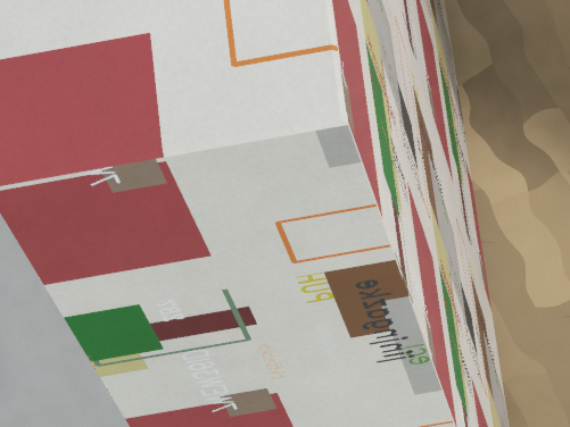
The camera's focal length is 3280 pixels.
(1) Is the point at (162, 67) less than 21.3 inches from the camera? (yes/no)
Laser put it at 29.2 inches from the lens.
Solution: No.
